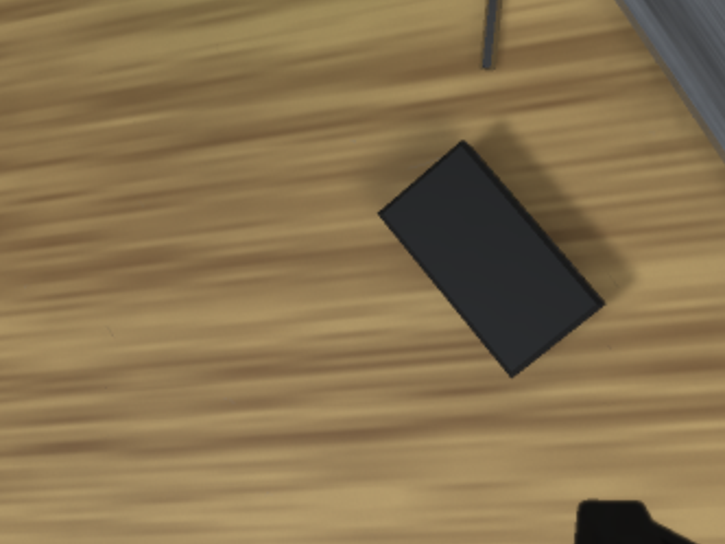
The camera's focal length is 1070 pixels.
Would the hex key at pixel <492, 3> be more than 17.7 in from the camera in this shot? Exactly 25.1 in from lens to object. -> yep
